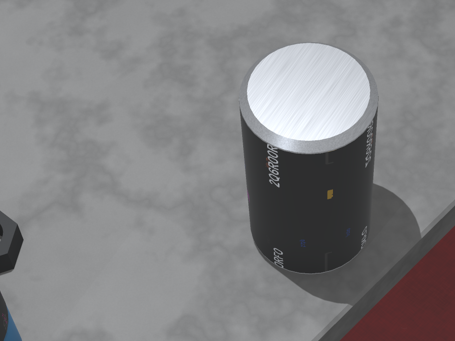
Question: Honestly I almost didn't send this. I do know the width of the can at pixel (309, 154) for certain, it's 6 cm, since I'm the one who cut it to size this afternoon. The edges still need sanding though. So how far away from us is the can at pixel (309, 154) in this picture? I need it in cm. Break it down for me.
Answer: True span ≈ 6.0 cm, as given
Opposite edges: (243, 153), (373, 162)
Apparent span = sqrt((373 - 243)^2 + (162 - 153)^2) = 130 px
Focal length ≈ 1240 px
Distance from the camera = focal length * true span / apparent span = 1240 * 6.0 / 130 = 57.2 cm
